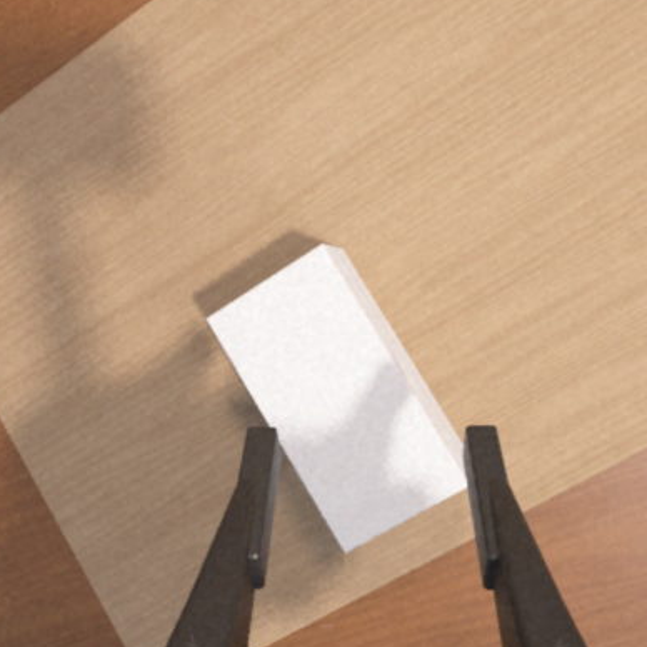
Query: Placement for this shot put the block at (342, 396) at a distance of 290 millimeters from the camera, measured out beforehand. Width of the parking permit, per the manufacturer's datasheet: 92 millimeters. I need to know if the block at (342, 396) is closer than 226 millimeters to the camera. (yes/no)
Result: No
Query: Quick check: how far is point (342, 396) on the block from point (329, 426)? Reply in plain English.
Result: It comes to 15 millimeters.
